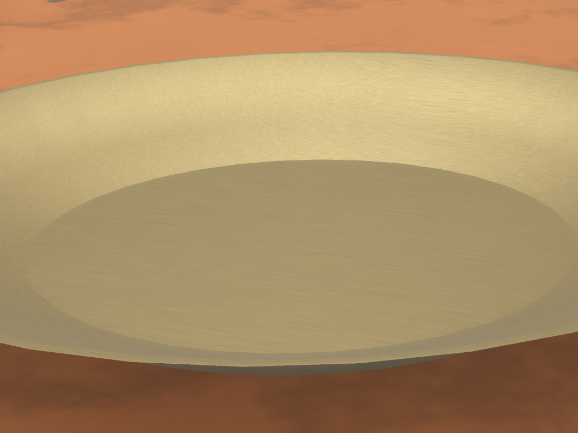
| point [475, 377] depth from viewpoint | 35.6 cm. |
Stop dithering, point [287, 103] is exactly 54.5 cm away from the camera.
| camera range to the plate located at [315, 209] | 47.5 cm. |
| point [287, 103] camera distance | 54.5 cm. |
